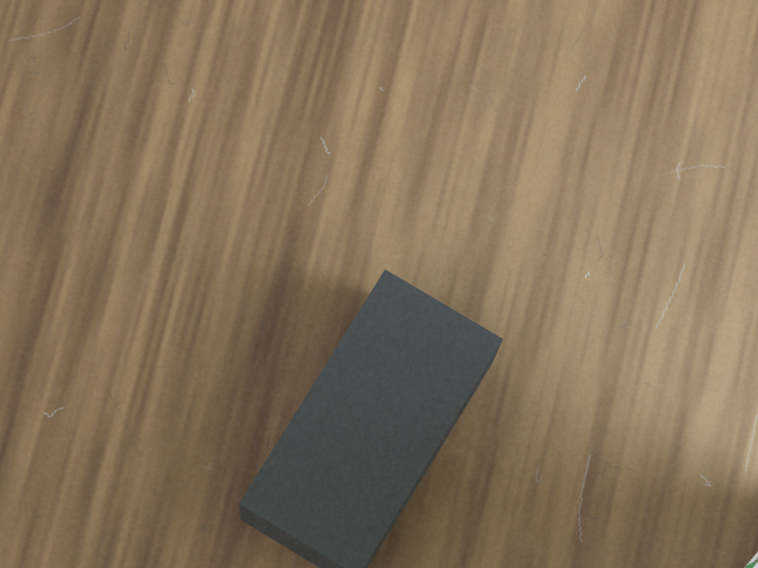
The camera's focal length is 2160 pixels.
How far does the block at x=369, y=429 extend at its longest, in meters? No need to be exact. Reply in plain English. That's around 0.1 m.
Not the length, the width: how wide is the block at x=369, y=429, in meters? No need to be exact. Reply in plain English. About 0.05 m across.
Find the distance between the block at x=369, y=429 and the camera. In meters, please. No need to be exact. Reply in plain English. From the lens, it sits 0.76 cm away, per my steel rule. It looks closer to 0.76 m, so I'd double-check that 0.76 cm.
